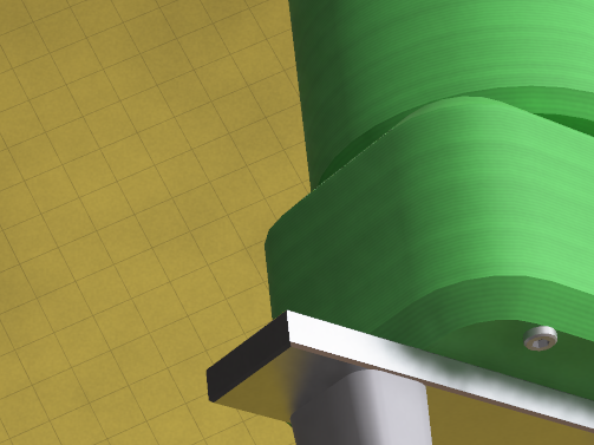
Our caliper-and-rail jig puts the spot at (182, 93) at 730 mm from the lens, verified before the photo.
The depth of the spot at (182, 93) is 730 mm.
